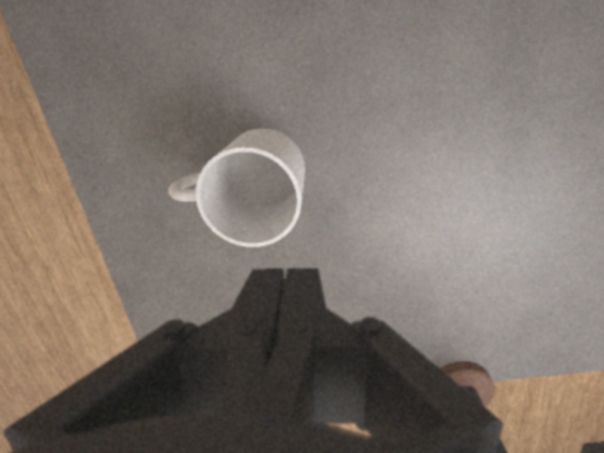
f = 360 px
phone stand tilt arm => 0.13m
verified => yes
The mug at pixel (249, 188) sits 0.393m from the camera.
